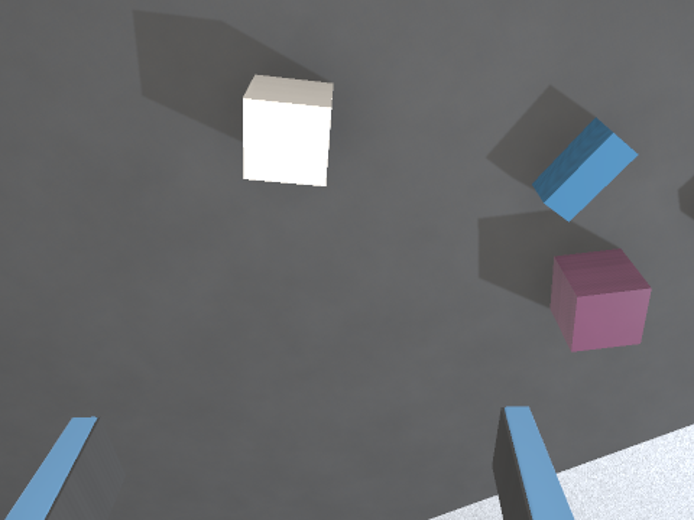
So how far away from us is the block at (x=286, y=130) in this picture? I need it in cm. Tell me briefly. 31.1 cm.
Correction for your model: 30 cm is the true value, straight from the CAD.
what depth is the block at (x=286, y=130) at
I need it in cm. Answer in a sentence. The camera is 30 cm from the block at (x=286, y=130).
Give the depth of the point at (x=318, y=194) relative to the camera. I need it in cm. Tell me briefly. Depth: 37.1 cm.
